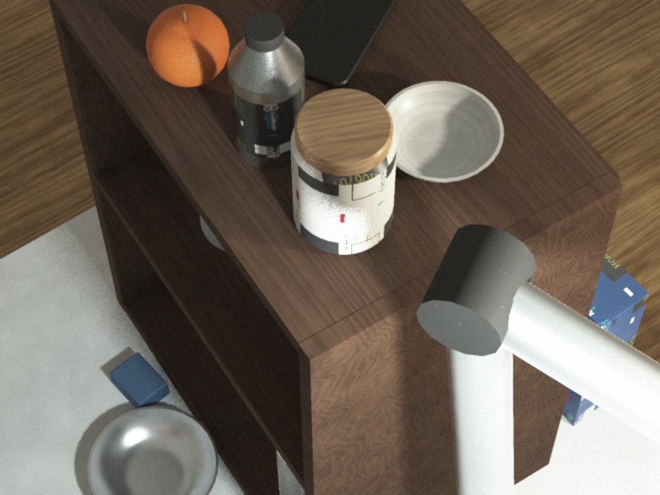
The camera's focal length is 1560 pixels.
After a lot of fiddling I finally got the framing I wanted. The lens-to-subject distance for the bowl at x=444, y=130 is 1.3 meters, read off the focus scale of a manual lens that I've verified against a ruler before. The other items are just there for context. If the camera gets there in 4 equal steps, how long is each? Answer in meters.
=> 0.325 meters
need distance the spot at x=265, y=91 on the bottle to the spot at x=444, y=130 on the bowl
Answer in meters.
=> roughly 0.178 meters
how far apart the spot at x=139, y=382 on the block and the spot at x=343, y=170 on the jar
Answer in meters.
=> roughly 0.678 meters
